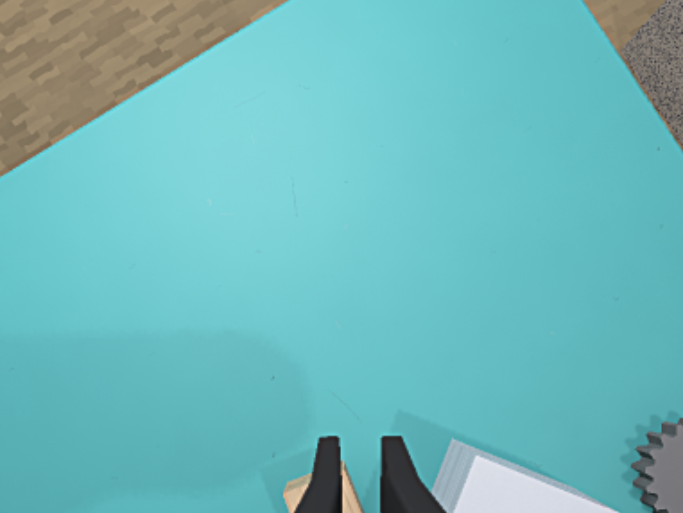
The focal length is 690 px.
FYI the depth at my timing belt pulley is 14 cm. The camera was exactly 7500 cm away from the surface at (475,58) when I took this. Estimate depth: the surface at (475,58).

Roughly 32.3 cm. The 7500 cm figure must have the wrong number or unit.

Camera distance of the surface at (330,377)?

30.2 cm

